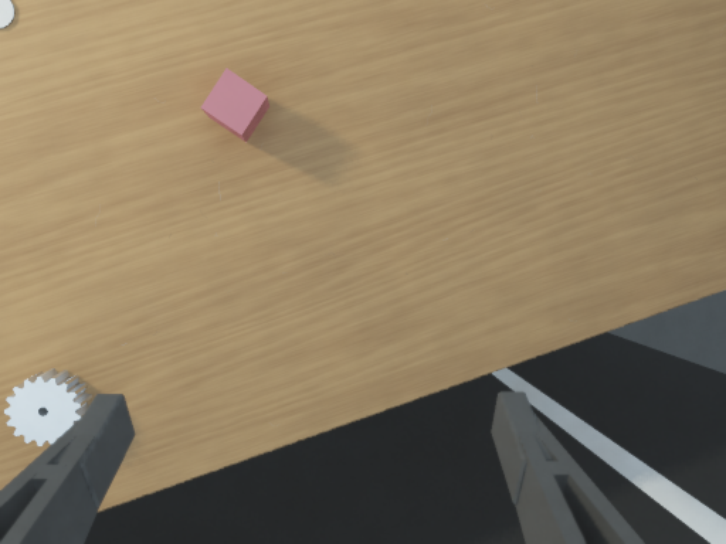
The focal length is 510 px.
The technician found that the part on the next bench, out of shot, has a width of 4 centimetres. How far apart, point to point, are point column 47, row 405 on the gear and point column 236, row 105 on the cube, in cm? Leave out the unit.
26.2
